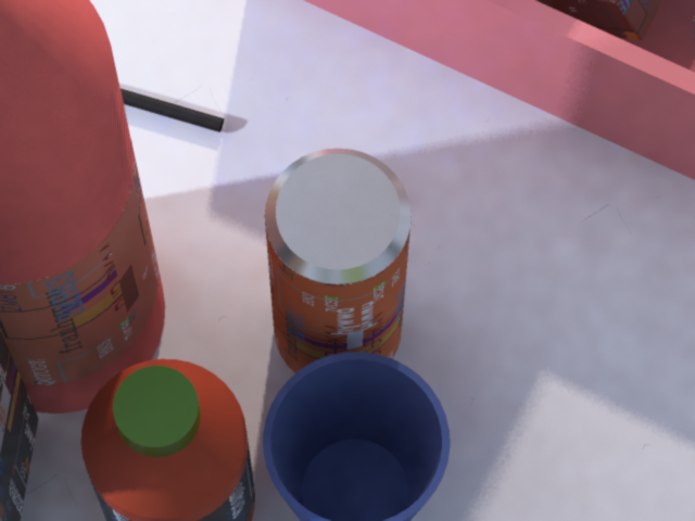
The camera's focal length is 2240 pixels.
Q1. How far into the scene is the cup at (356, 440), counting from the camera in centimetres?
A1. Approx. 91.1 cm

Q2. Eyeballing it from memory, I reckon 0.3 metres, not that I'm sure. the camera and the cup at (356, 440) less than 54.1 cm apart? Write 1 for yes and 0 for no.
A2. 0

